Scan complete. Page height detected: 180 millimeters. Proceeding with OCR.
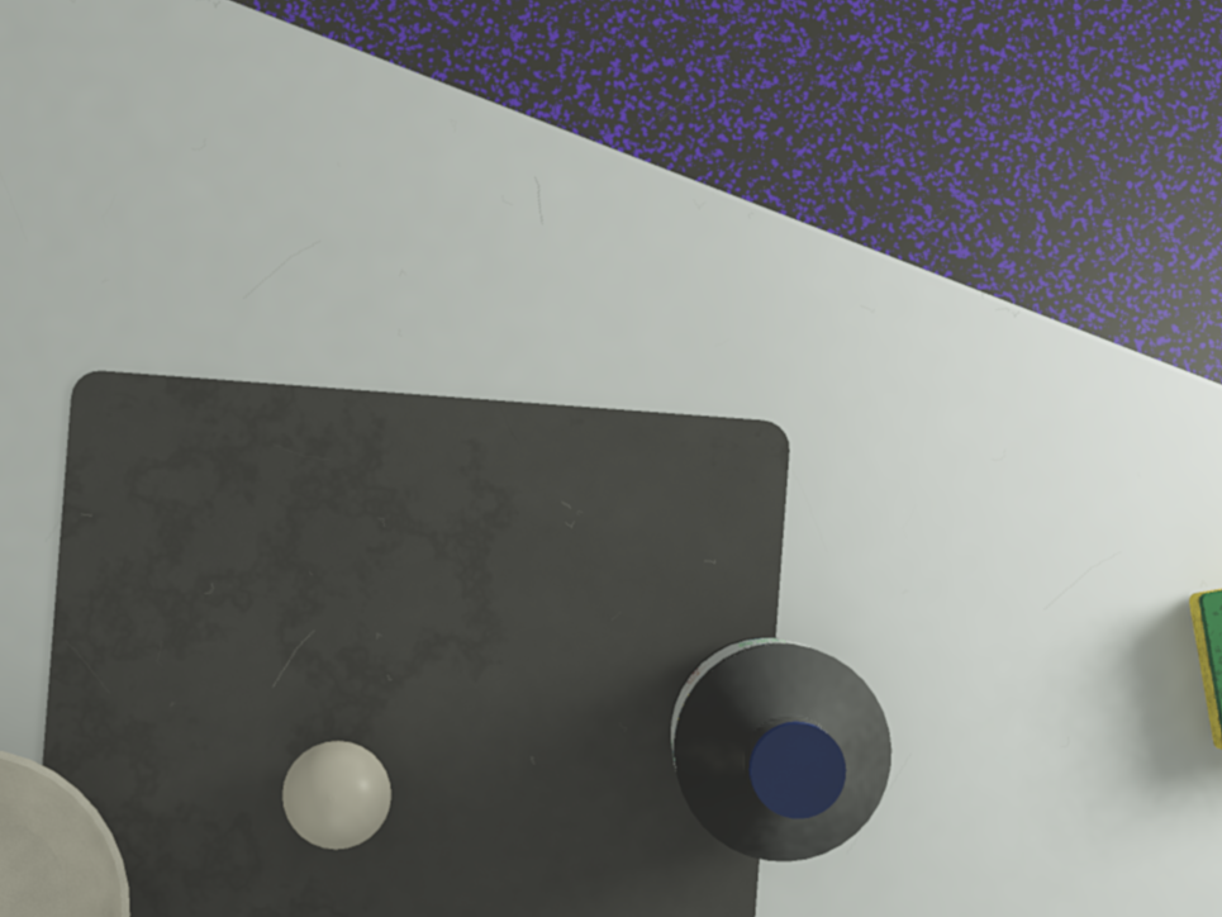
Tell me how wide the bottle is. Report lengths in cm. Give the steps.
Depth ≈ 114.5 cm
Endpoints: (673, 749), (890, 749)
Apparent span = 890 − 673 = 217 px
Focal length ≈ 3300 px
Actual span = depth × apparent span / focal length = 114.5 × 217 / 3300 = 7.5 cm
